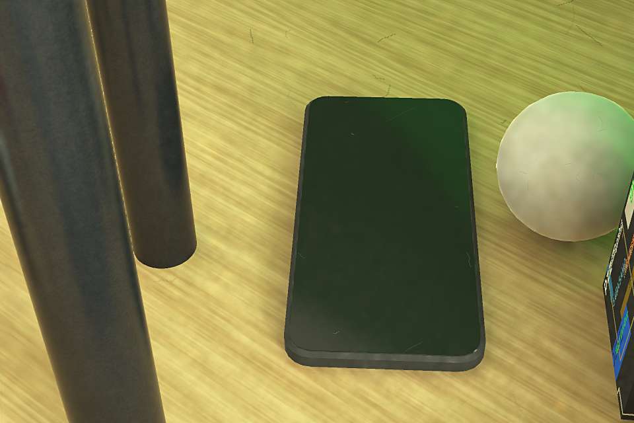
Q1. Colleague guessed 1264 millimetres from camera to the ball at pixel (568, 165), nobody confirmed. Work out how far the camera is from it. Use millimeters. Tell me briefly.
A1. Its depth is about 366 millimetres.

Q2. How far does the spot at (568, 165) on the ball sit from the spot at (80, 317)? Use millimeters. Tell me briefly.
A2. They're about 201 millimetres apart.

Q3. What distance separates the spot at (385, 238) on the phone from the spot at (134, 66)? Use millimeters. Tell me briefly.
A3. My estimate is 120 millimetres.

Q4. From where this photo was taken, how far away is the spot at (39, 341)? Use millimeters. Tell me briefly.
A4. The spot at (39, 341) sits about 371 millimetres away.

